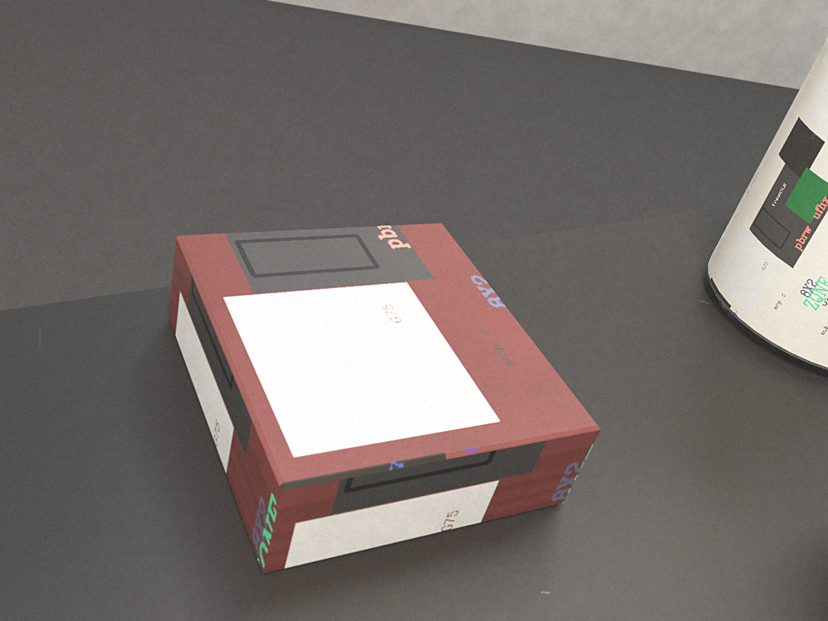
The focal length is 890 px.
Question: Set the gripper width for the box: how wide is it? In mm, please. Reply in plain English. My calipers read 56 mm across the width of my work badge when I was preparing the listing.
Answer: Edge to edge, the box spans 80 mm.

